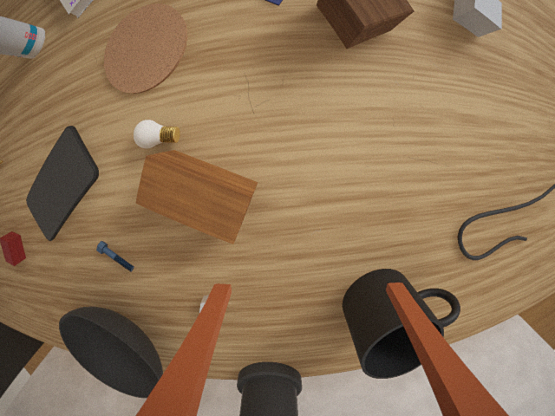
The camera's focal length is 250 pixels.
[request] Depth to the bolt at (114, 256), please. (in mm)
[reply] roughly 231 mm
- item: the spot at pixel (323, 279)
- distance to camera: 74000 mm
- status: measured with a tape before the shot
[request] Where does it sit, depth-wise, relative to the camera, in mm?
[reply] Roughly 243 mm. The 74000 mm figure must have the wrong number or unit.
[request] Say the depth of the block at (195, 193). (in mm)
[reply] roughly 165 mm
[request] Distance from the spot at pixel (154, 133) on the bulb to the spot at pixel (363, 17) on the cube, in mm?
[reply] roughly 181 mm
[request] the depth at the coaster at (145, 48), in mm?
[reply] roughly 174 mm
